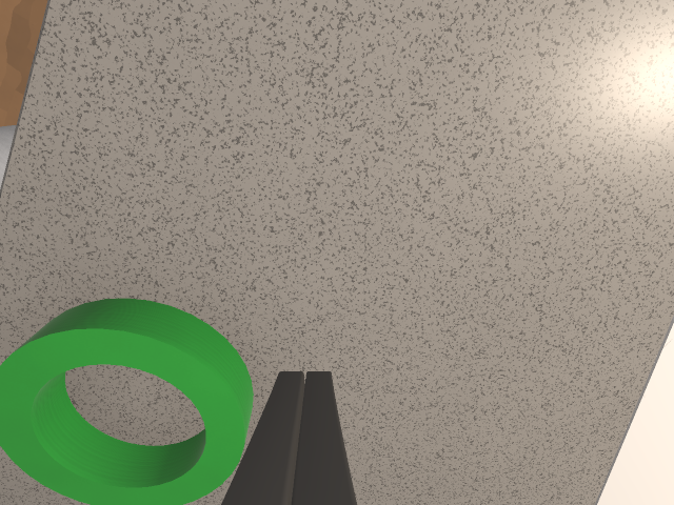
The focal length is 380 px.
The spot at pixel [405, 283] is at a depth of 7 in.
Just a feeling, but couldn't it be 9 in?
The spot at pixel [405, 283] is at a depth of 7 in.
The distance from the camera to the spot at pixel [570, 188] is 6 in.
